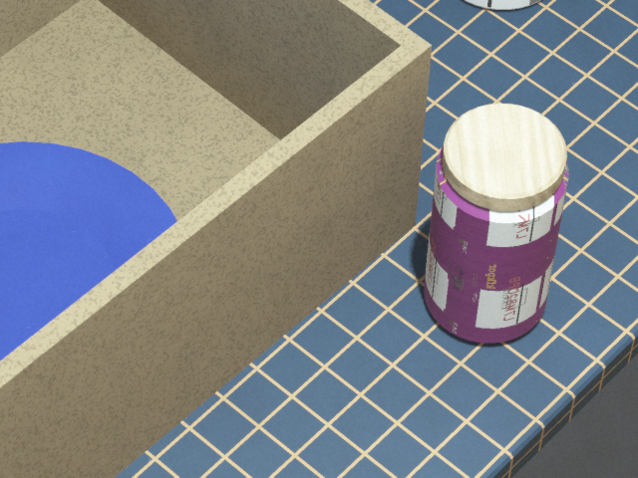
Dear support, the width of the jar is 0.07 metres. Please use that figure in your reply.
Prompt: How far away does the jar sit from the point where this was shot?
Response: The jar has a depth from the camera of 1.21 metres.

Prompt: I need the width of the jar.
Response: Measured across, the jar comes to 0.07 metres.

